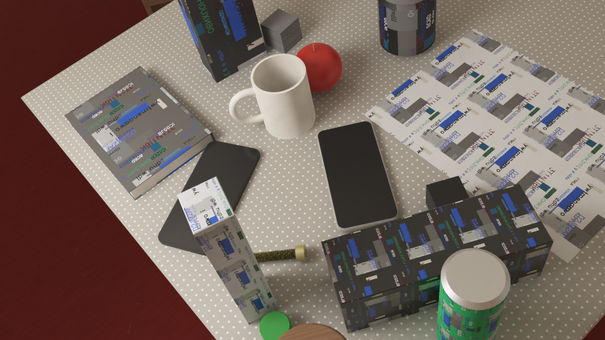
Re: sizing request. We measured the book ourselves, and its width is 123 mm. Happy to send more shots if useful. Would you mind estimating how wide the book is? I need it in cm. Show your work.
Real size ~ 12.3 cm (given)
No estimate is needed, so the answer is 12.3 cm.
